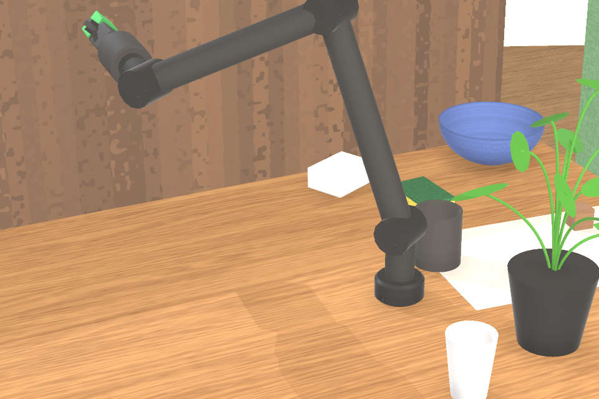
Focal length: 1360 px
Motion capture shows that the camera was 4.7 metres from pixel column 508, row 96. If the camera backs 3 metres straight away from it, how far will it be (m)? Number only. 7.7
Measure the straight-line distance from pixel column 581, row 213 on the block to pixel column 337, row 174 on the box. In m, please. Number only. 0.4
